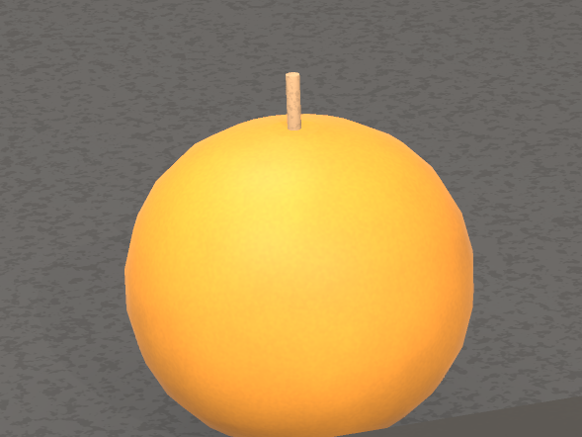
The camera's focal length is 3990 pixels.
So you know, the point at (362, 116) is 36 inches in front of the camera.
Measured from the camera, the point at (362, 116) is 36 inches away.
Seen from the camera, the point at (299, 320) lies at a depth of 27.7 inches.
